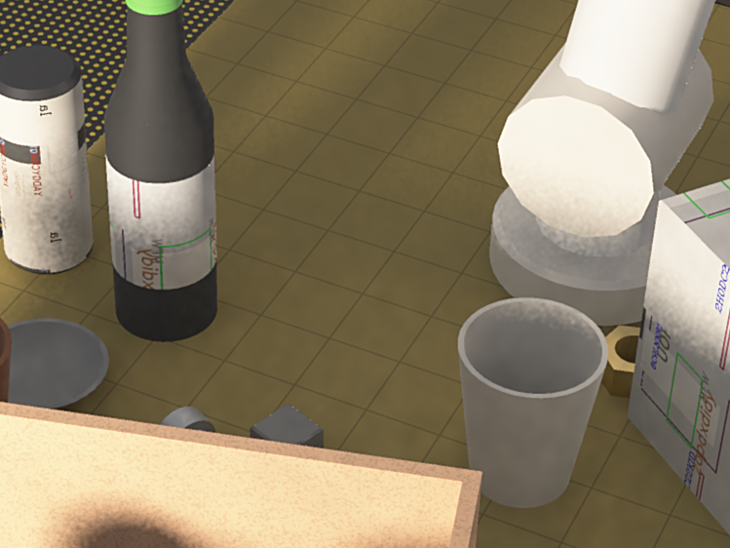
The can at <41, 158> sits 1221 millimetres from the camera.
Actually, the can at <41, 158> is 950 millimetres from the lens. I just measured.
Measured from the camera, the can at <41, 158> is 950 millimetres away.
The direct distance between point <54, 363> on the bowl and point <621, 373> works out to 250 millimetres.
